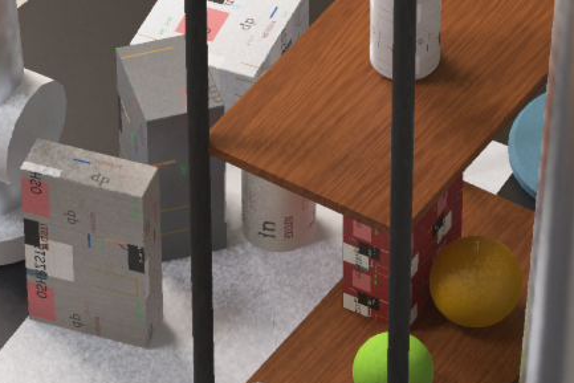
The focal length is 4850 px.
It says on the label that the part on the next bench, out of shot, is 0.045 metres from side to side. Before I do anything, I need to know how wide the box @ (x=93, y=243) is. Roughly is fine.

around 0.1 metres

